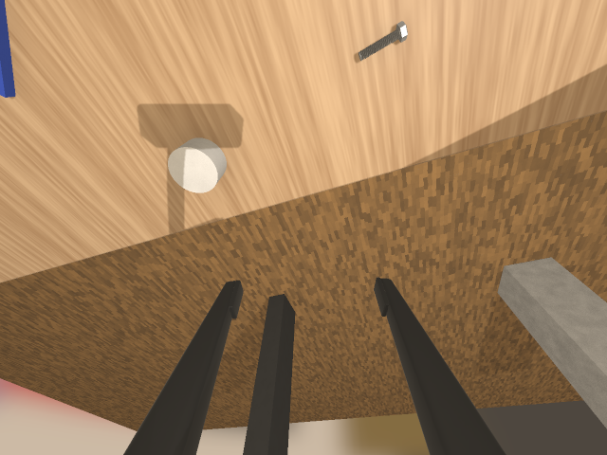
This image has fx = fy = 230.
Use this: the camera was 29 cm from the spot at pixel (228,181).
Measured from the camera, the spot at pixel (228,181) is 29 cm away.
